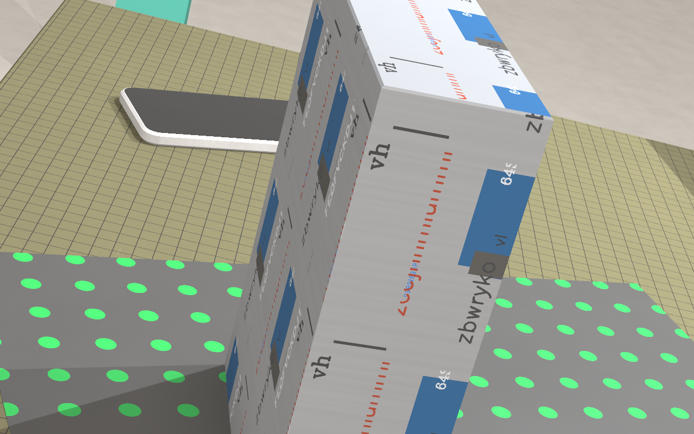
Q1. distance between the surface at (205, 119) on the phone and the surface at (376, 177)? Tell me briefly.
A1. ~450 mm

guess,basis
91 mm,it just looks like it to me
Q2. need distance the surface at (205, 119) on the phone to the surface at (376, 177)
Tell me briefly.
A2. 450 mm or so.

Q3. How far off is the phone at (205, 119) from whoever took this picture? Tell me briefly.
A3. Depth: 886 mm.

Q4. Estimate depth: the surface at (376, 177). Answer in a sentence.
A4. The camera is 449 mm from the surface at (376, 177).

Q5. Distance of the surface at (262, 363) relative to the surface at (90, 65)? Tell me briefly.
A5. Around 438 mm, point to point.

